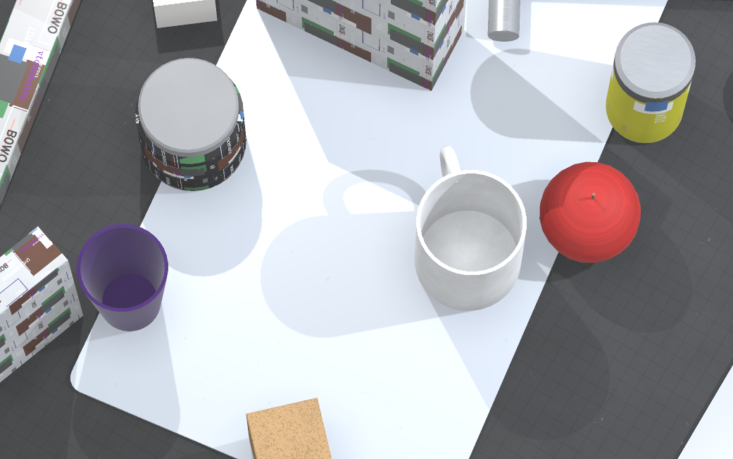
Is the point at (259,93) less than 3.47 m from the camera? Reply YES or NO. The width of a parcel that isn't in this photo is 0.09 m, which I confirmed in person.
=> YES
